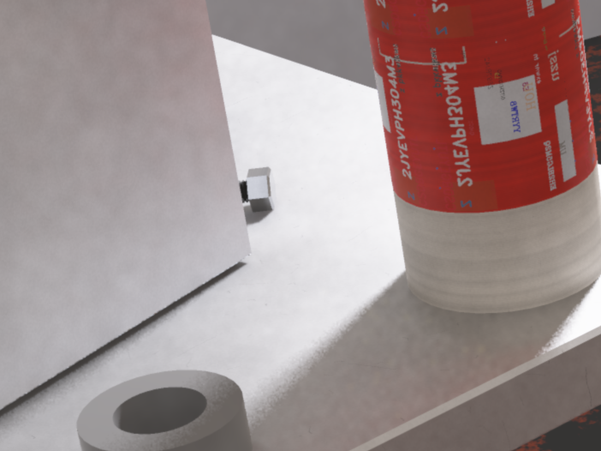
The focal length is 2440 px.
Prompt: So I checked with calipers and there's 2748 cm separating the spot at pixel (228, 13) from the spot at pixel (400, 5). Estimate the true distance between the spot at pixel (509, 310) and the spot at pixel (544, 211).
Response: 39mm.

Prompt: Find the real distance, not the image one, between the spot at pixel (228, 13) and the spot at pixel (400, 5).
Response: Roughly 2748mm. The 2748 cm figure must have the wrong number or unit.

